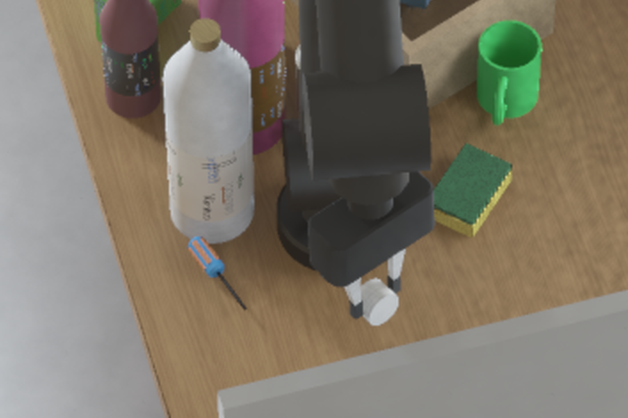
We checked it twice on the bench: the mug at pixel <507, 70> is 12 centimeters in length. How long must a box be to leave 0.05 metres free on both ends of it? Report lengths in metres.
0.22 metres

